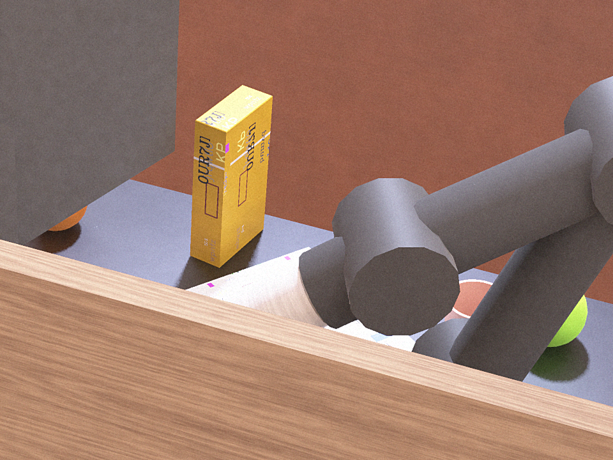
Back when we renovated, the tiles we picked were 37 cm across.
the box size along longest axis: 19 cm
